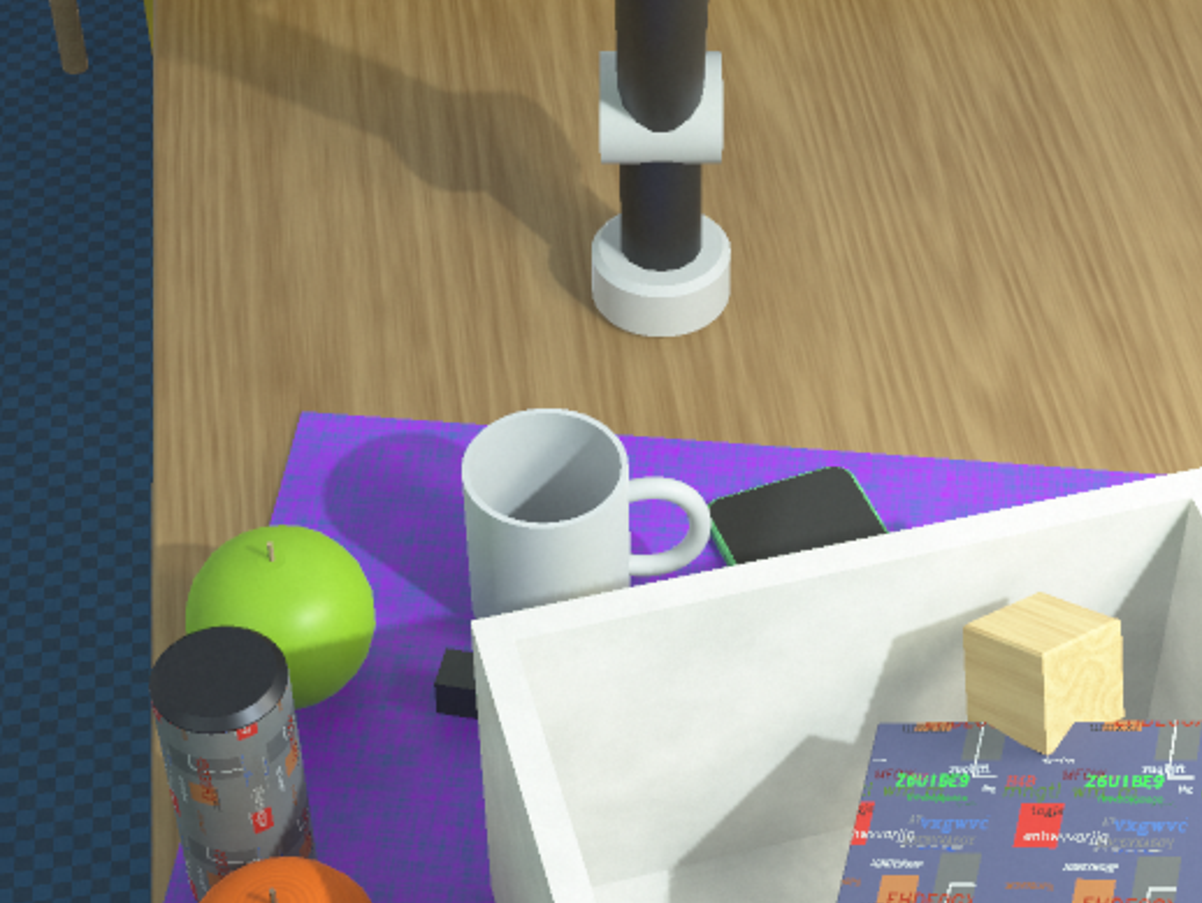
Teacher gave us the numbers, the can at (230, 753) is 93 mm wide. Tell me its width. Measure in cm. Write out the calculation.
Actual size ≈ 9.3 cm (from the question)
Answer: 9.3 cm
